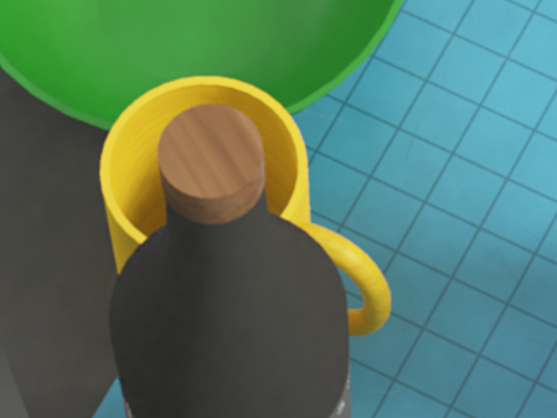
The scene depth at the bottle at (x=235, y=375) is 37 inches.
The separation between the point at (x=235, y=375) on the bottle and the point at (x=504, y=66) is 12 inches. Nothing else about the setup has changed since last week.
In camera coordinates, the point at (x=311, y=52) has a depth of 46 inches.
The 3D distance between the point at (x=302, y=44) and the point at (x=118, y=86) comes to 3 inches.
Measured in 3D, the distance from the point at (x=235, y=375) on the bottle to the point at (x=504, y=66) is 12 inches.
